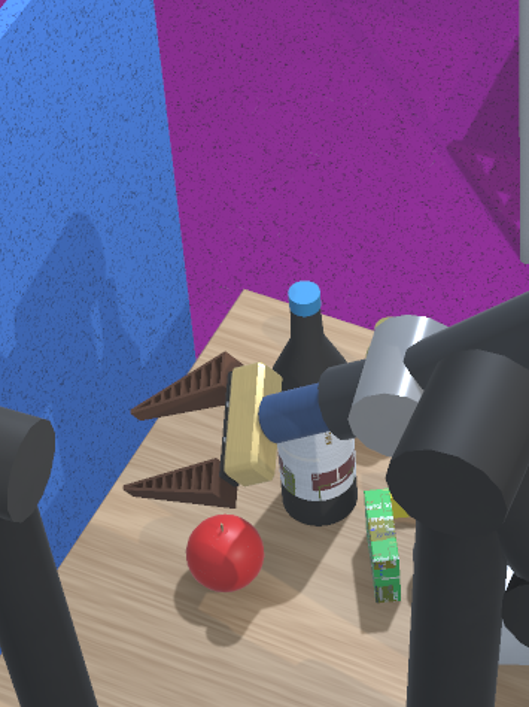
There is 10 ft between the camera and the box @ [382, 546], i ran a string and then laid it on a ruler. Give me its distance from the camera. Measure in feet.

10

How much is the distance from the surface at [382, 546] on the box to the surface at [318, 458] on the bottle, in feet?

0.4

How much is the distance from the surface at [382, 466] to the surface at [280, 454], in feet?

0.5

